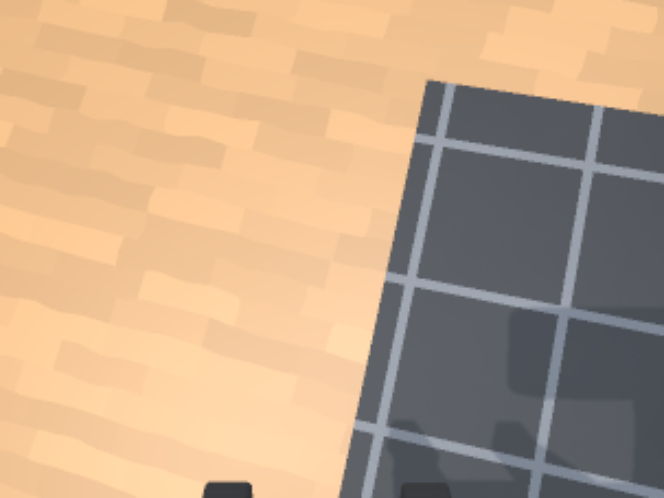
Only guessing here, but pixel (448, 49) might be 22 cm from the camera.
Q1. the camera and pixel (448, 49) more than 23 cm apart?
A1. yep

